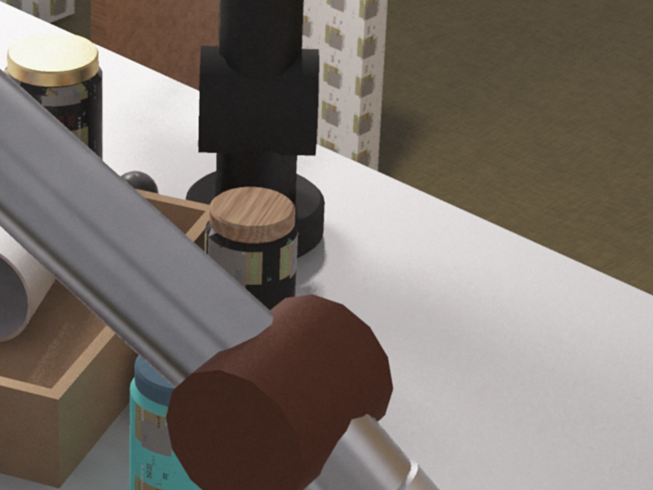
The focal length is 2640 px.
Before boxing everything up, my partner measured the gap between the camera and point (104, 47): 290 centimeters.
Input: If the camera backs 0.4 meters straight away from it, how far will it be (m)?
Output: 3.3 meters
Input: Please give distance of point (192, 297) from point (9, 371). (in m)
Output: around 0.48 meters
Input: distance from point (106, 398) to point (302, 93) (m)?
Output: around 0.25 meters
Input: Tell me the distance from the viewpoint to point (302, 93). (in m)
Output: around 1.64 meters
